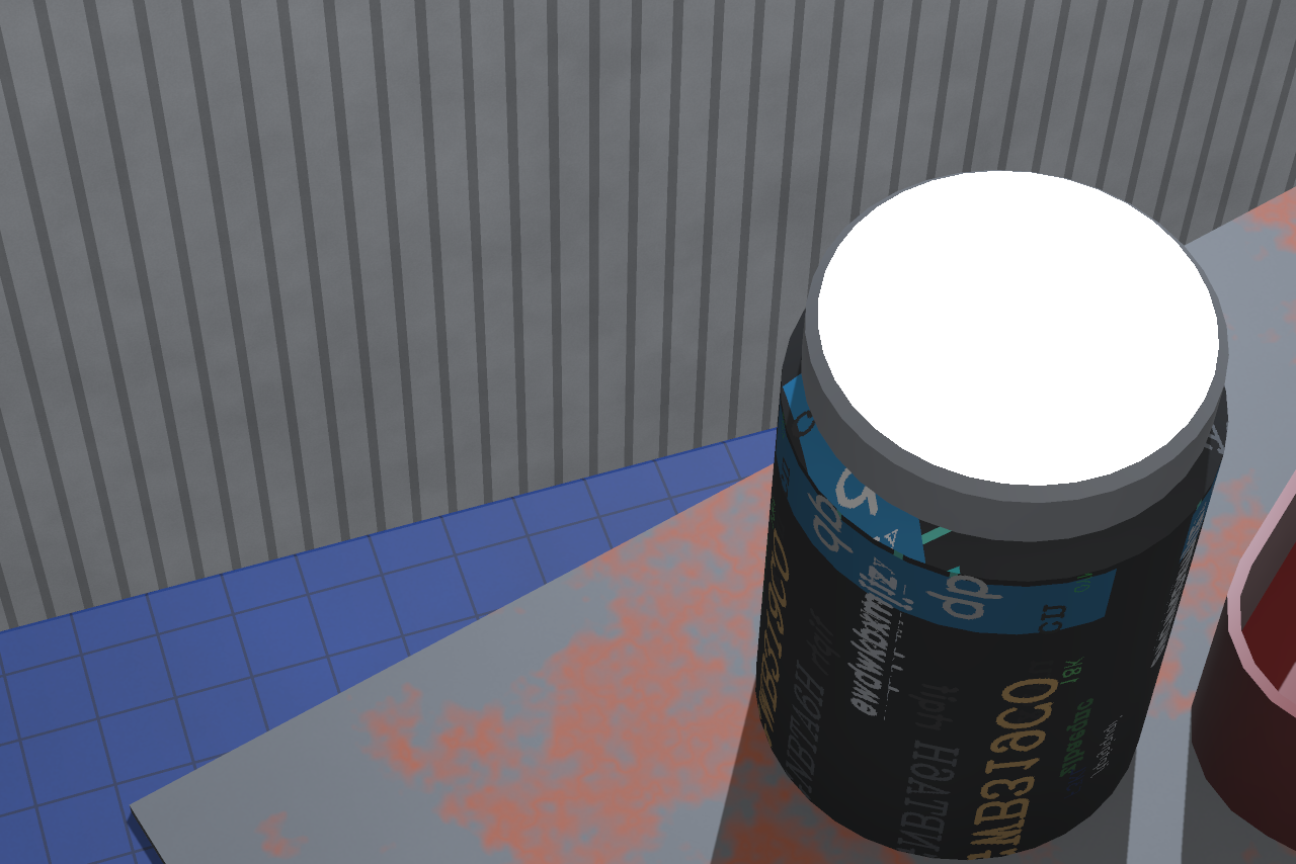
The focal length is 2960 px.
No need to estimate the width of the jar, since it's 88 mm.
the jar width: 88 mm
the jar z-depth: 558 mm
